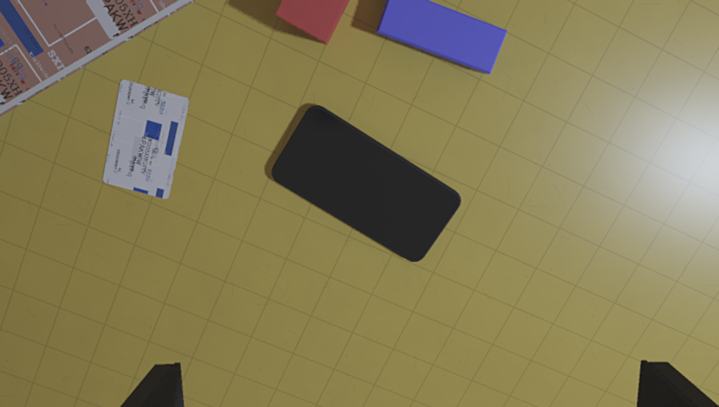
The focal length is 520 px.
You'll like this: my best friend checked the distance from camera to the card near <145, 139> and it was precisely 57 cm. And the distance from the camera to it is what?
The depth is 57 cm.
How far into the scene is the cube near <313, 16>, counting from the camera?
49.4 cm.
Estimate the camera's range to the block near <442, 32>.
The camera is 52.5 cm from the block near <442, 32>.
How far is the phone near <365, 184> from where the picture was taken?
That's 58 cm.
